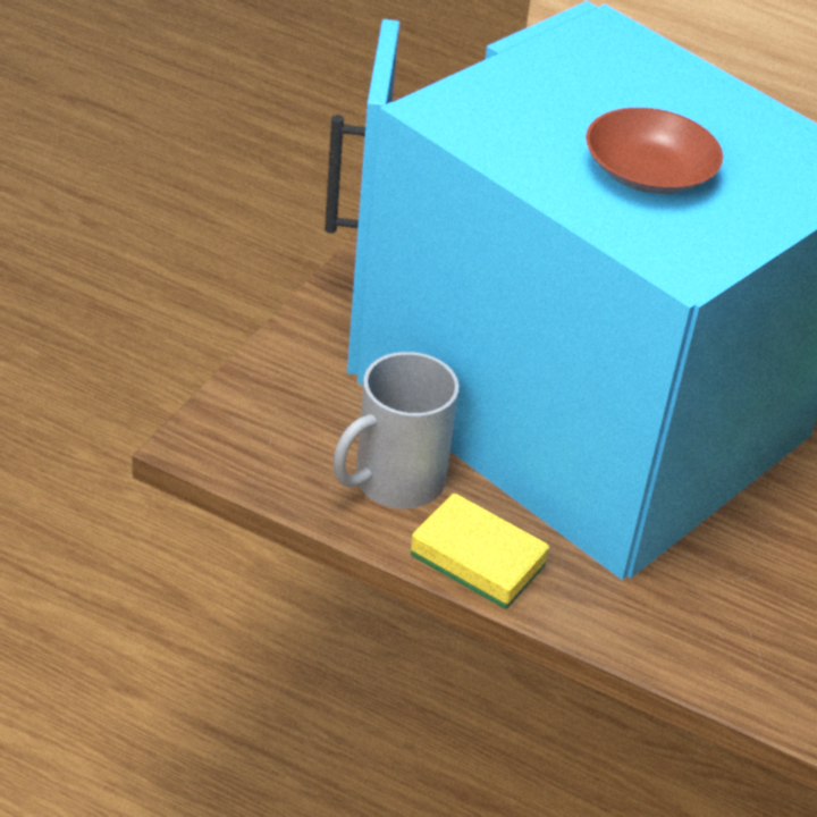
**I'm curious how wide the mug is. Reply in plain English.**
The mug: about 0.08 meters.

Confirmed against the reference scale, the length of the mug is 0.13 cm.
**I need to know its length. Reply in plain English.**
About 0.13 meters, going by the photo. Is 0.13 cm a typo?

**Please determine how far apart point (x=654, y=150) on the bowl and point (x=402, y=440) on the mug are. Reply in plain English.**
approx 0.3 meters

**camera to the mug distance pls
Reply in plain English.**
Roughly 1.37 meters.

